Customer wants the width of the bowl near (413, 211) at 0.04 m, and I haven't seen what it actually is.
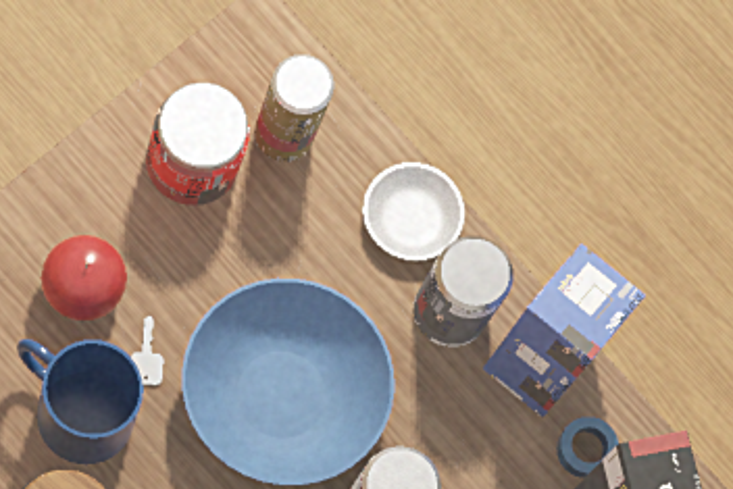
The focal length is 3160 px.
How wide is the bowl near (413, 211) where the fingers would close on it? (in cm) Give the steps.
Distance ≈ 277.0 cm
Endpoints: (378, 176), (446, 244)
Apparent span = √((446 − 378)² + (244 − 176)²) = 96 px
Physical span = distance × apparent span ÷ focal length = 277.0 × 96 ÷ 3160 = 8.4 cm
